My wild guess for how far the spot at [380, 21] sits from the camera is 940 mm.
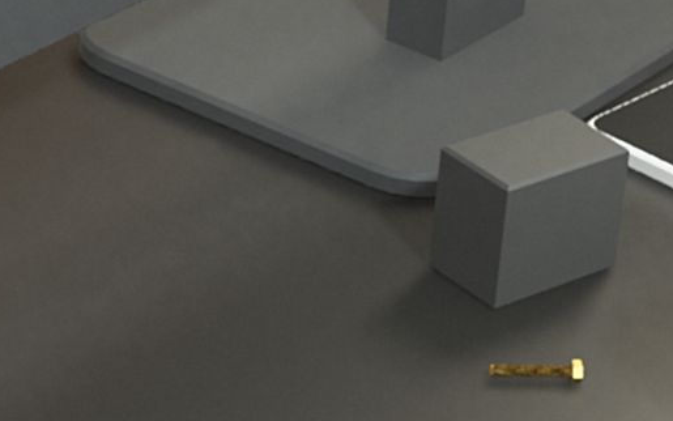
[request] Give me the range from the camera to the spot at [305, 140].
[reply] Estimated at 1144 mm.
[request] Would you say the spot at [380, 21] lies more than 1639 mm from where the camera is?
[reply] No
